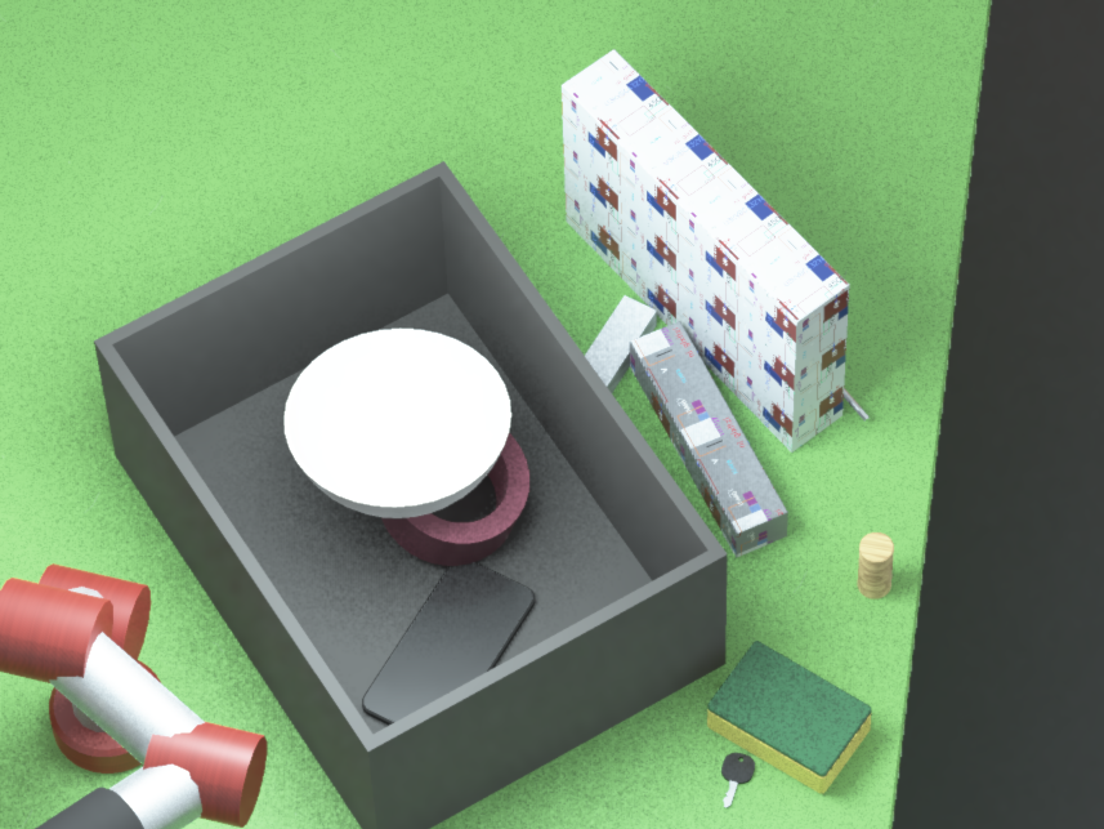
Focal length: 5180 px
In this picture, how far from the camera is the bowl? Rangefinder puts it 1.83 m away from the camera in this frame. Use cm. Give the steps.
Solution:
Distance from the camera = 183.0 cm (as stated)
So the depth is 183.0 cm.
